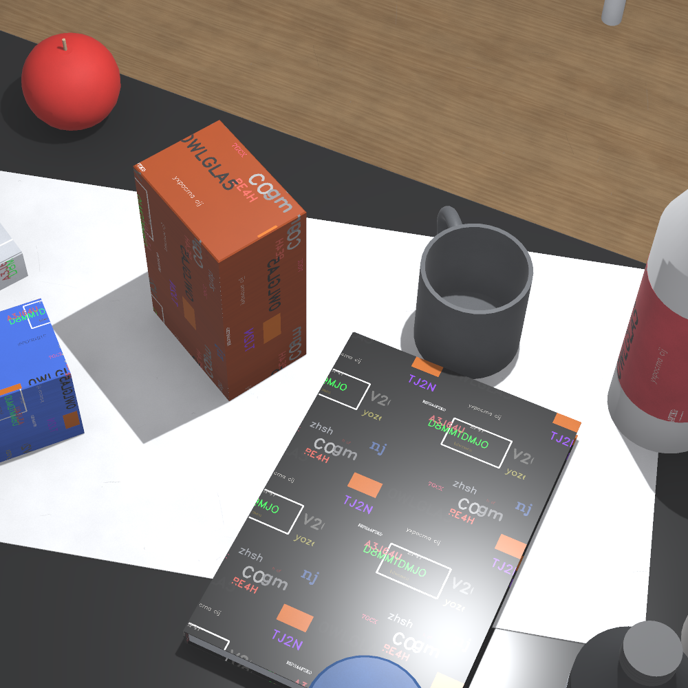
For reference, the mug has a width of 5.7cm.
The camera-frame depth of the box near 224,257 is 72.8cm.
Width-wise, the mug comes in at 5.7cm.
